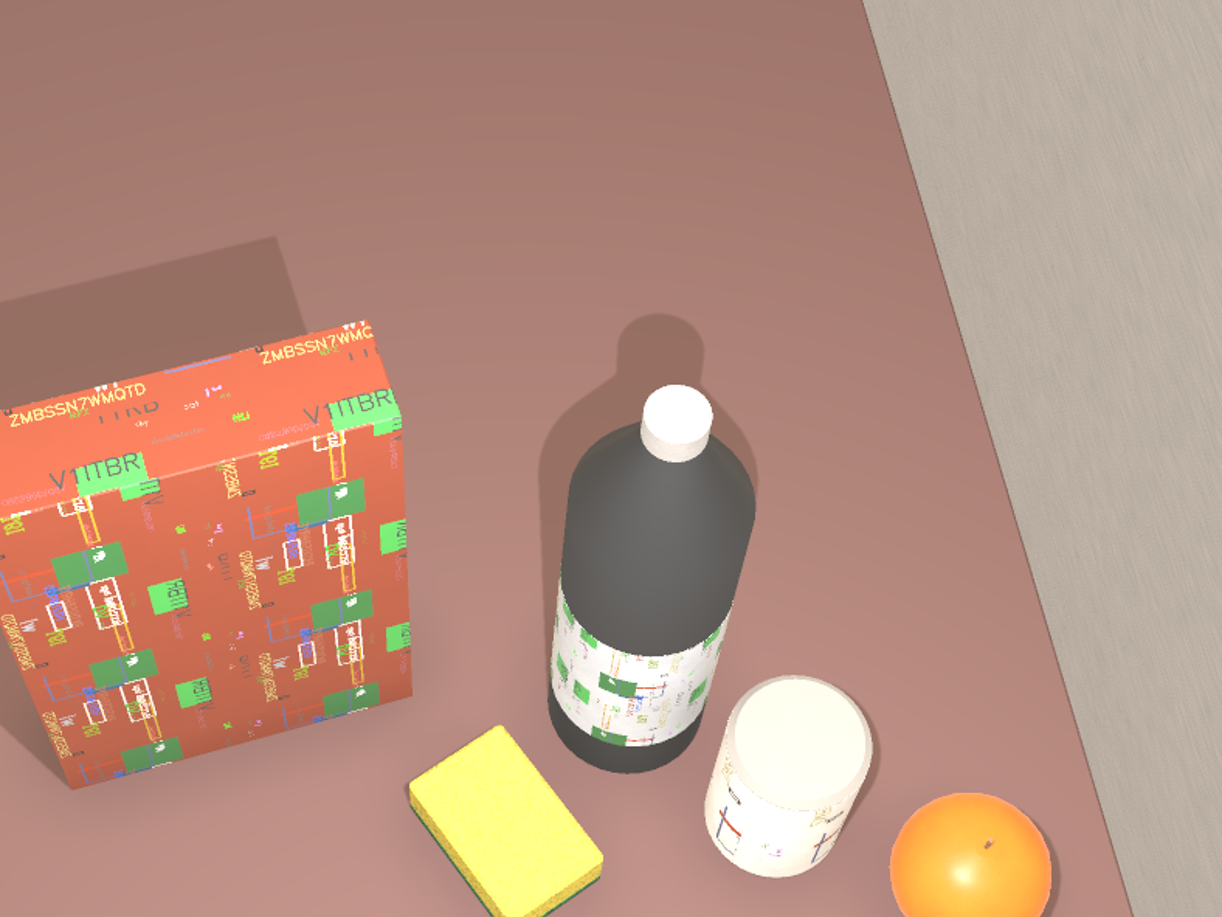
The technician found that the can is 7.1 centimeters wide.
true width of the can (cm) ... 7.1
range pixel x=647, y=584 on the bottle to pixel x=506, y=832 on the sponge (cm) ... 21.4
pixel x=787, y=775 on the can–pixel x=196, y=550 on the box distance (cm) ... 31.7
